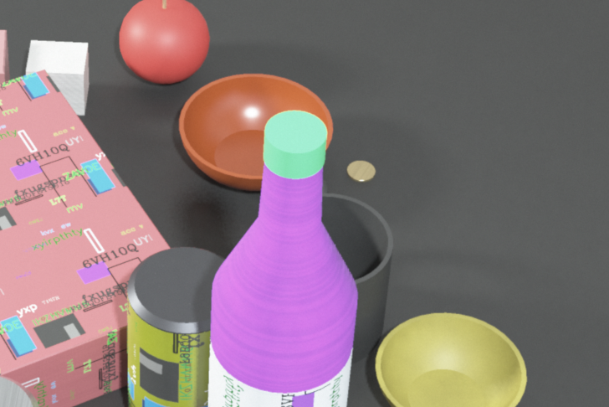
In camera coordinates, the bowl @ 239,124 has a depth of 140.7 cm.
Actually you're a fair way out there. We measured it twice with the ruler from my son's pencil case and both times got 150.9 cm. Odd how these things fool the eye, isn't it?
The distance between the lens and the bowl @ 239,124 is 150.9 cm.
